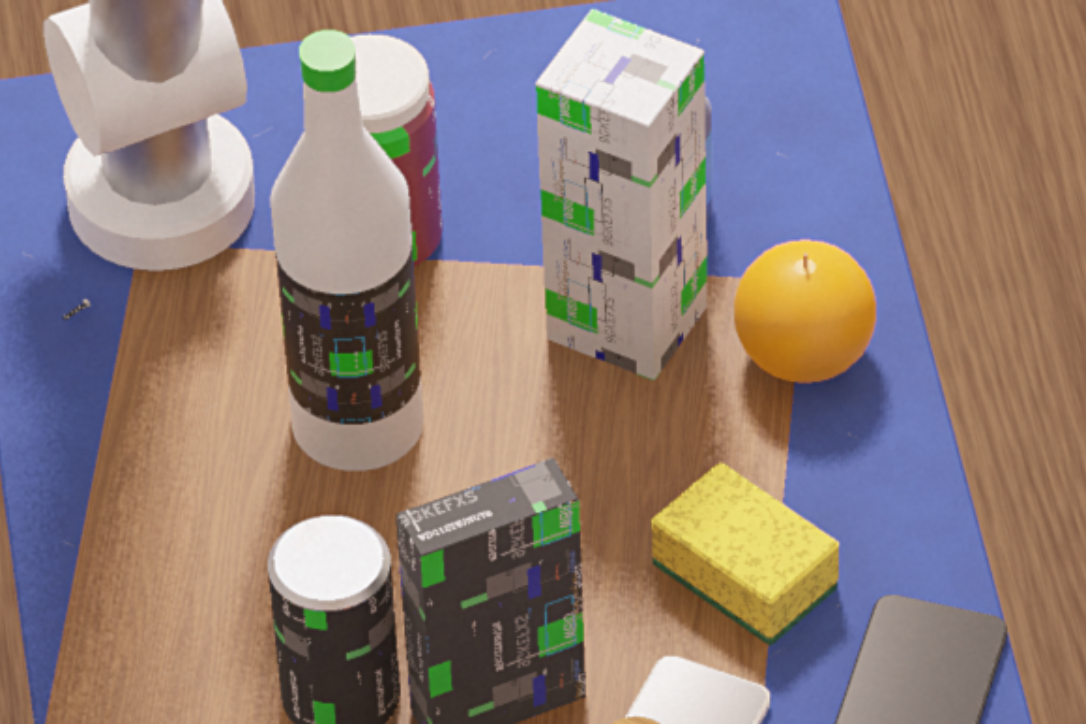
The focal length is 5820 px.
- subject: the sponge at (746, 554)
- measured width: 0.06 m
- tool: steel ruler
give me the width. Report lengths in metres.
0.06 m, as you mentioned.
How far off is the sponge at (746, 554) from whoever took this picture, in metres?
2.88 m.
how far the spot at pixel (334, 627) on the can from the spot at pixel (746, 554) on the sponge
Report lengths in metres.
0.22 m
